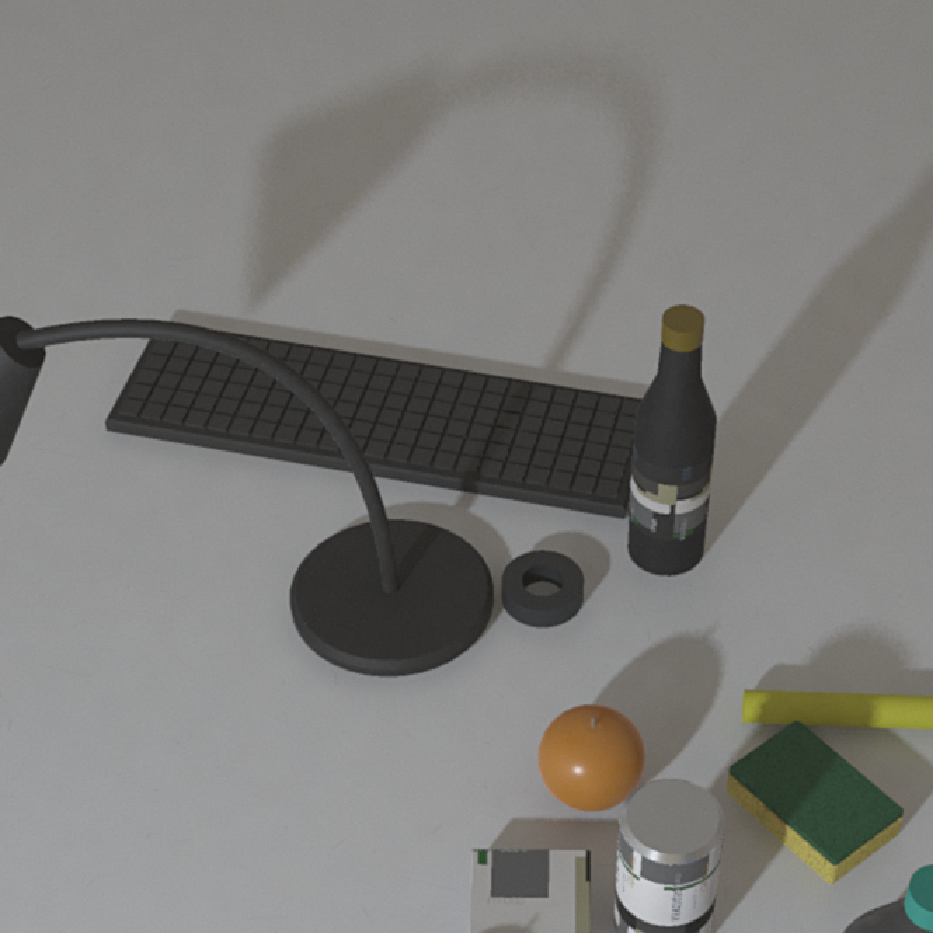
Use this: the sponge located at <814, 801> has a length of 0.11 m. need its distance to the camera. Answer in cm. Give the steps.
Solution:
Real size = 11.0 cm (your figure)
Endpoints: (756, 748), (873, 852)
Size in pixels = sqrt((873 - 756)^2 + (852 - 748)^2) = 157 px
Focal length ≈ 2040 px
Depth = focal length * real size / size in pixels = 2040 * 11.0 / 157 = 142.9 cm
